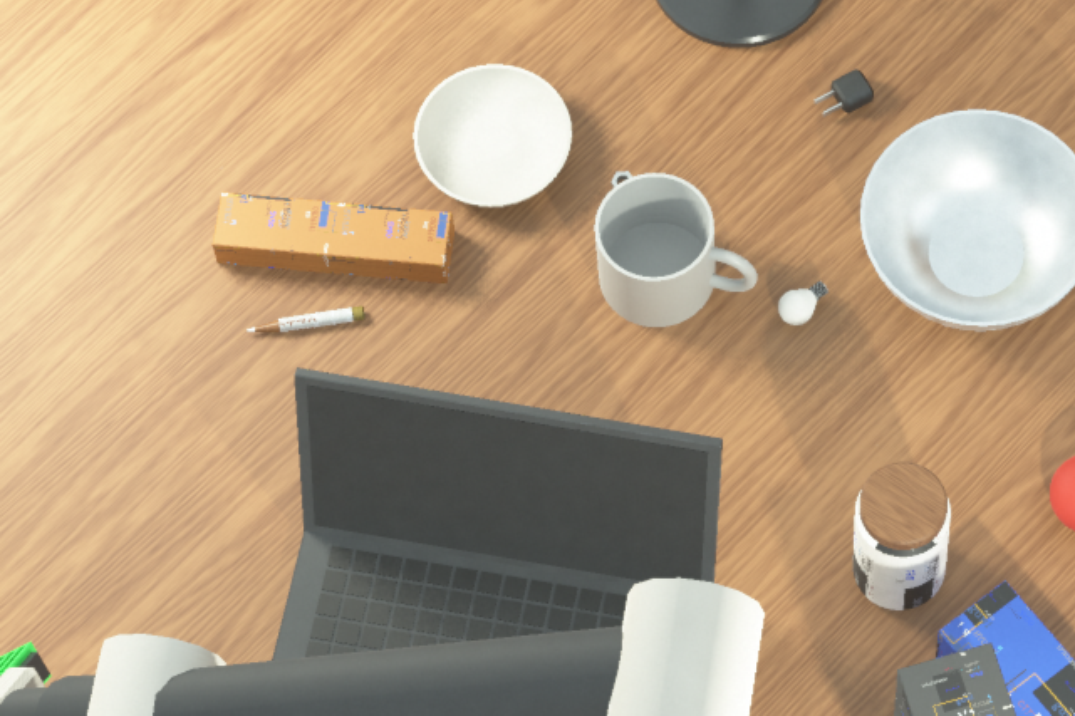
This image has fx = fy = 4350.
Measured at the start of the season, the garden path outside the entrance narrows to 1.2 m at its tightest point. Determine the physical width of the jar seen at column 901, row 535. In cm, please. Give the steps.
Distance ≈ 314.9 cm
Opposite edges: (854, 536), (948, 536)
Size in the image = 948 − 854 = 94 px
Physical size = distance × size in the image ÷ focal length = 314.9 × 94 ÷ 4350 = 6.8 cm
